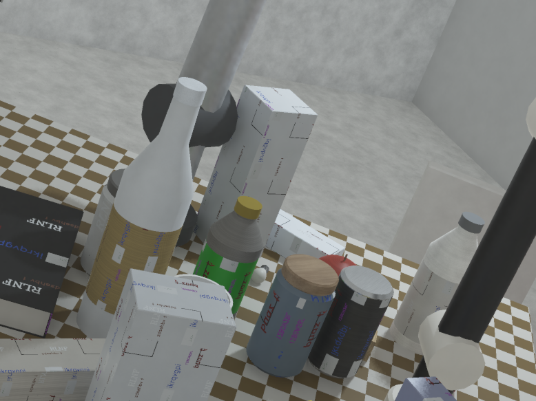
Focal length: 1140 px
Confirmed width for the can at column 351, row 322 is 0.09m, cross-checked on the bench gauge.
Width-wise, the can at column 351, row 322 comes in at 0.09m.
